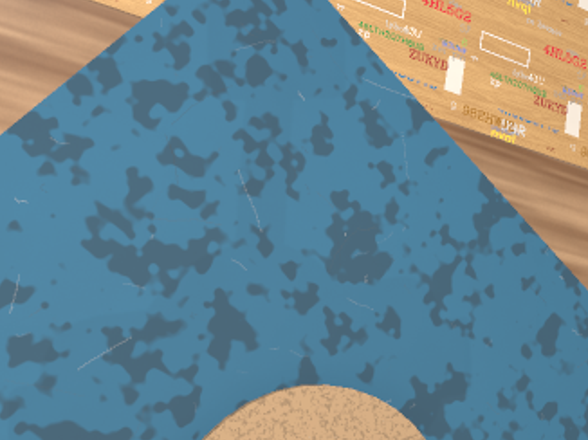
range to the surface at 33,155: 18.5 centimetres.
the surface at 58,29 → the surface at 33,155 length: 4.2 centimetres.
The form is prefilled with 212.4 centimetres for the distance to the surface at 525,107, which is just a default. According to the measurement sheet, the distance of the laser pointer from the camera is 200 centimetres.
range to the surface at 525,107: 123.6 centimetres.
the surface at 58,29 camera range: 19.6 centimetres.
